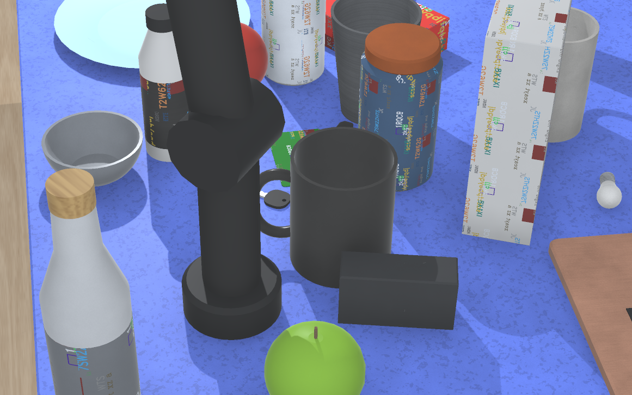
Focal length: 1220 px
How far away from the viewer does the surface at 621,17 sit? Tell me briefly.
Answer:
Estimated at 139.5cm.
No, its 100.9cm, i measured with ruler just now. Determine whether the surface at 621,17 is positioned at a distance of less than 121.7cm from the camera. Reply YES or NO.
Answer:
YES
